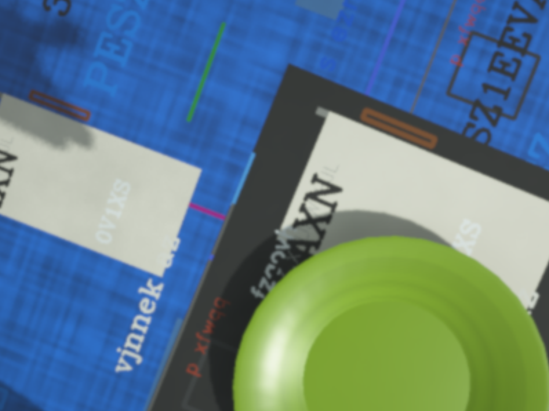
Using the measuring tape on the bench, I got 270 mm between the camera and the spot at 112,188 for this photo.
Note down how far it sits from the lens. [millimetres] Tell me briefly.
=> 270 mm, going by the figure you gave.
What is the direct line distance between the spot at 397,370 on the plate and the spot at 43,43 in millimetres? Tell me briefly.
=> Straight line: 265 mm.
